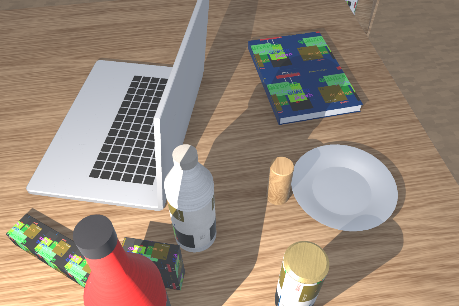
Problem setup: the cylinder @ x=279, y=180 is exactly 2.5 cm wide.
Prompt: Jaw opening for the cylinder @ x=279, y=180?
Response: 2.5 cm

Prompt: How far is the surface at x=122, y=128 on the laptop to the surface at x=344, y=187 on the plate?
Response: 29.6 cm

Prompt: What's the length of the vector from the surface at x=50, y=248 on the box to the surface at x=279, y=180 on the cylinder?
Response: 24.9 cm

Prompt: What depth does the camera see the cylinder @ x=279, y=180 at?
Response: 45.1 cm

